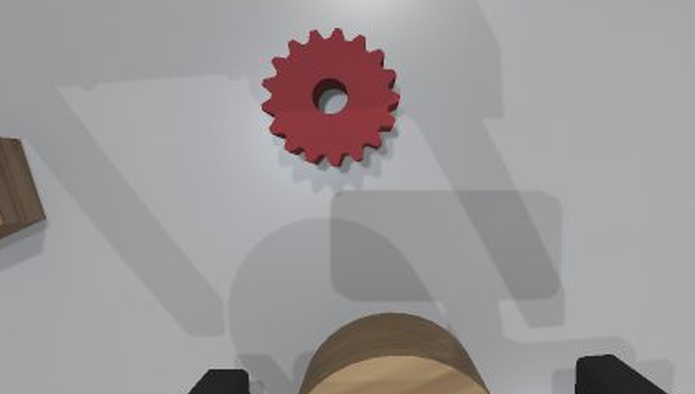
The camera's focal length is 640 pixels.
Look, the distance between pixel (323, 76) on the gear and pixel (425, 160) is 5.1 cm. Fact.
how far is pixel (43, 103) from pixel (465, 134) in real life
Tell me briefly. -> It comes to 16.5 cm.
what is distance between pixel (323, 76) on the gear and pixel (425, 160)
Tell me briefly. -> Using the given value, 5.1 cm.
